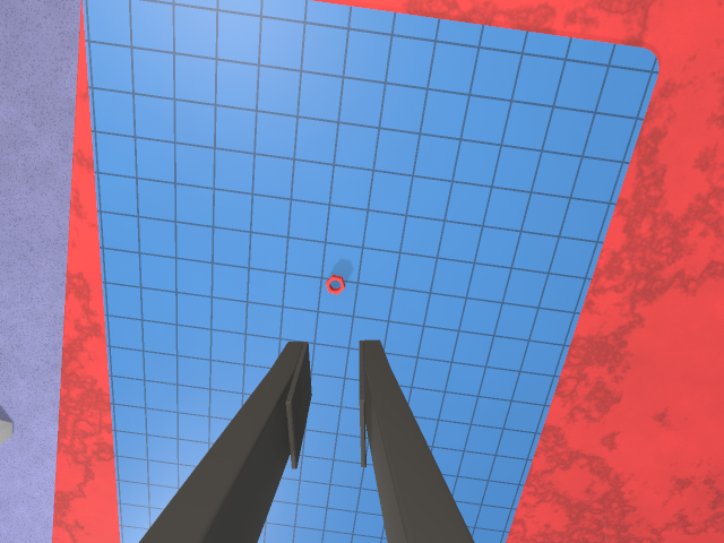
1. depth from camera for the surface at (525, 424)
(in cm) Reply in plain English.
Maybe 23.9 centimeters.
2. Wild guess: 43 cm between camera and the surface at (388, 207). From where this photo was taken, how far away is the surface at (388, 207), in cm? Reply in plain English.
Its depth is about 20.2 centimeters.
